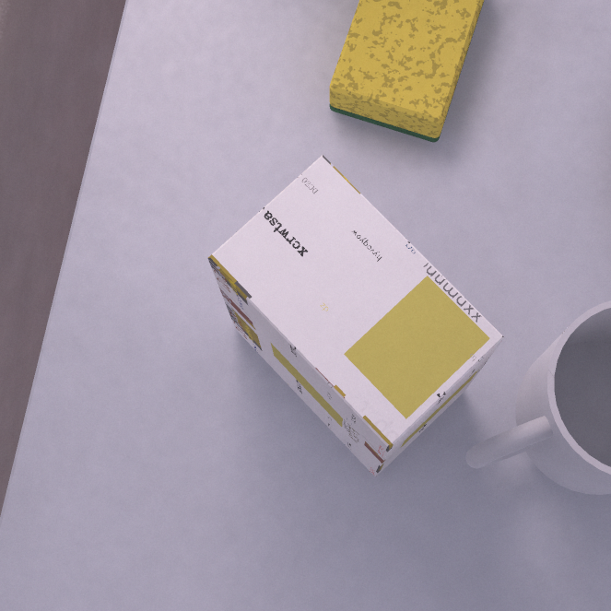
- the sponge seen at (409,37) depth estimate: 0.66 m
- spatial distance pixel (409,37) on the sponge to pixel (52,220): 0.364 m
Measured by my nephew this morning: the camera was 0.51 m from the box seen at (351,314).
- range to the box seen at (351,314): 0.51 m
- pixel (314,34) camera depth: 0.703 m
